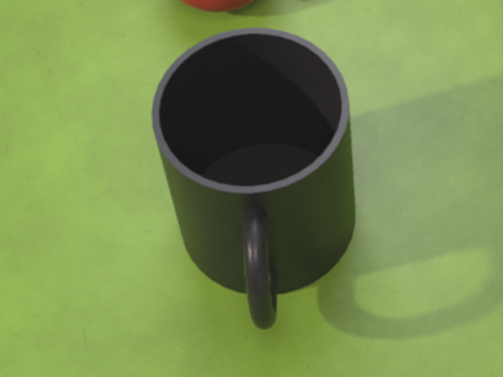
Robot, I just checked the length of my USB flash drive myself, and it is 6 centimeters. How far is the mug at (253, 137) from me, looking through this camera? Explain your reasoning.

Real span: about 12.3 cm
Edges: (229, 31), (298, 288)
Apparent span = sqrt((298 - 229)^2 + (288 - 31)^2) = 266 px
Focal length: about 1500 px
Distance = focal length * real span / apparent span = 1500 * 12.3 / 266 = 69.4 cm
